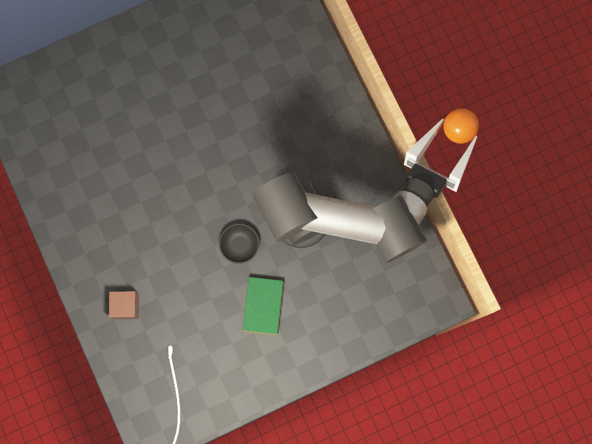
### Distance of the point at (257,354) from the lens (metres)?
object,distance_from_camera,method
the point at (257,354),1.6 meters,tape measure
Relative to the camera, the point at (257,354) sits at a depth of 1.6 meters.

